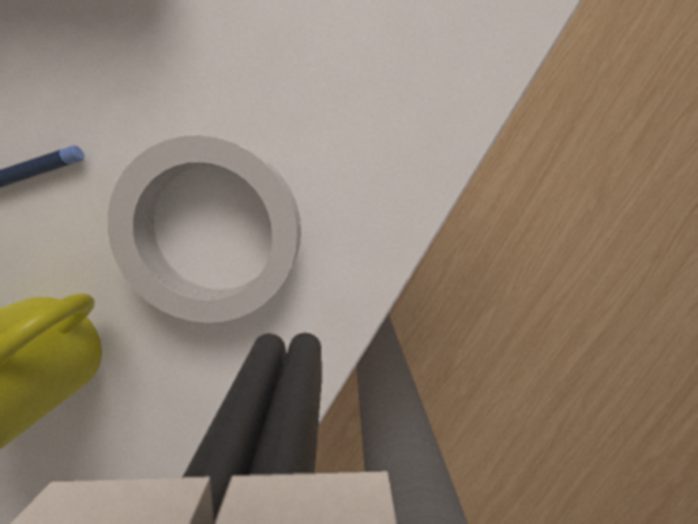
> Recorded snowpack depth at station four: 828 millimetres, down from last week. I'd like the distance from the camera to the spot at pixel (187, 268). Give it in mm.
234
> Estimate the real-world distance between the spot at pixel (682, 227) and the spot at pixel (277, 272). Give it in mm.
1119
